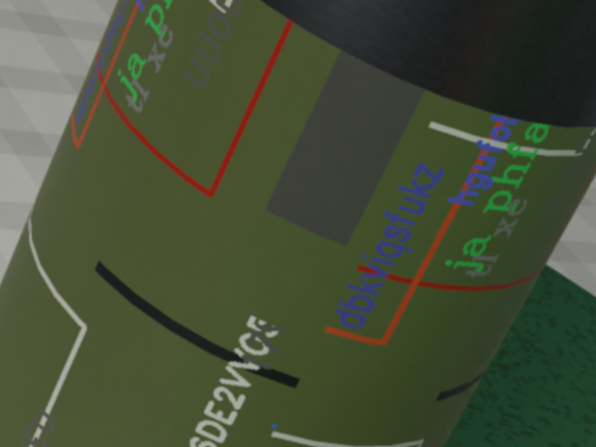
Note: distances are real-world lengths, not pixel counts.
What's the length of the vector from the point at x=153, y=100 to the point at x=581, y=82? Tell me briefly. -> That's roughly 53 mm.
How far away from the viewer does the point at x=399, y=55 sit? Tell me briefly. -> Looks like 212 mm.
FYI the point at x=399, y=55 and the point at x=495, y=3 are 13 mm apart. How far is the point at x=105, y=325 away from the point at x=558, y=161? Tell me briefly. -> It comes to 63 mm.
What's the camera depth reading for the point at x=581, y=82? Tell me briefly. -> That's 225 mm.
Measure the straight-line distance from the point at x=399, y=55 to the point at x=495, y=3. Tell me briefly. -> Straight line: 13 mm.
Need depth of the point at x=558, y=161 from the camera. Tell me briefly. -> The depth is 232 mm.
